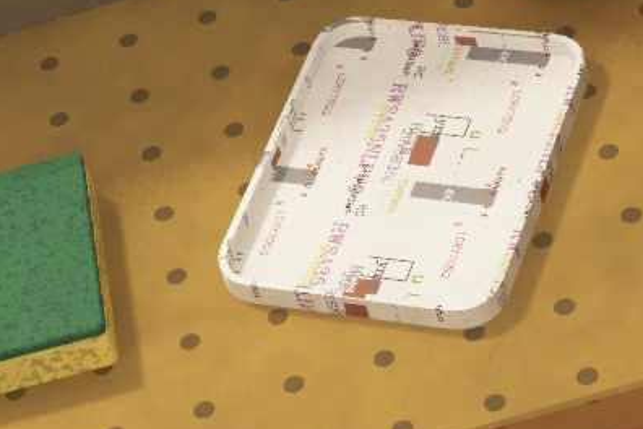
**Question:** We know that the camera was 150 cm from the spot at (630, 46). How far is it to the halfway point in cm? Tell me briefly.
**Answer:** That comes to 75 centimetres.

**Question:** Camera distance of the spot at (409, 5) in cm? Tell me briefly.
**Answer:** The spot at (409, 5) is at a depth of 155 centimetres.

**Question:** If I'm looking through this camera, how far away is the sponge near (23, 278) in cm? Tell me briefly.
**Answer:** The sponge near (23, 278) has a depth from the camera of 144 centimetres.

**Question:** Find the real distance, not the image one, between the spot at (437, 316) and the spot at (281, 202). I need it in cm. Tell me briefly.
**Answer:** The straight-line distance between the spot at (437, 316) and the spot at (281, 202) is 12 centimetres.

